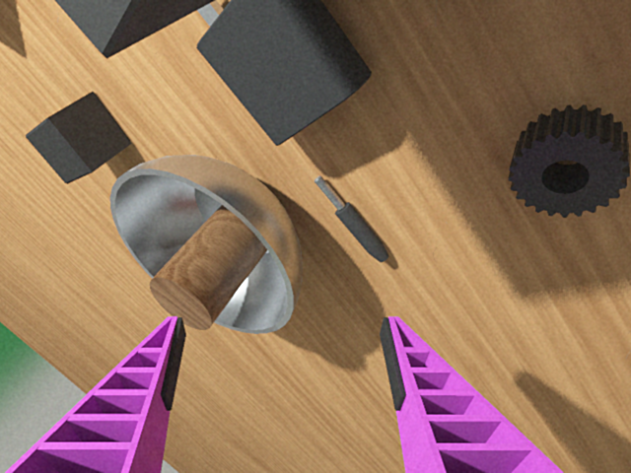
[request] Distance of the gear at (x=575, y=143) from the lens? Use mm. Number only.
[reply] 124
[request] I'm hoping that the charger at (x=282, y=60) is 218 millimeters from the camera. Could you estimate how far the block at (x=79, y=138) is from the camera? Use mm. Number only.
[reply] 211
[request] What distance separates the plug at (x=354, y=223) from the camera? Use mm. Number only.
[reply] 192
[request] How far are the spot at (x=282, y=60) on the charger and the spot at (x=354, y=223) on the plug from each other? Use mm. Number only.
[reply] 79
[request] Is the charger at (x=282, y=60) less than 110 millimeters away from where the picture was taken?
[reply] no
